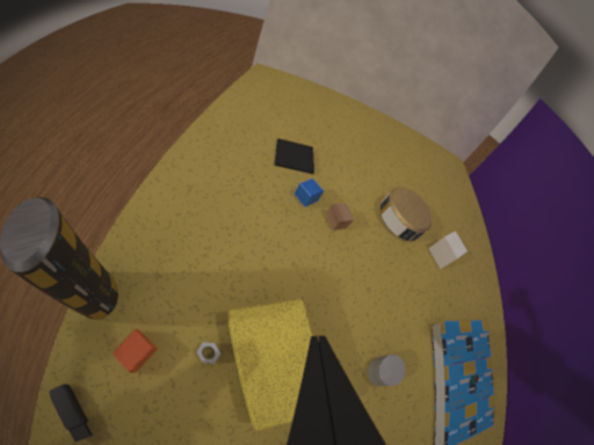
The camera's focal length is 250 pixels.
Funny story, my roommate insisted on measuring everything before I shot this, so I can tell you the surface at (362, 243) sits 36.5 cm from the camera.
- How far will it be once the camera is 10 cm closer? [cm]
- That comes to 26.5 cm.
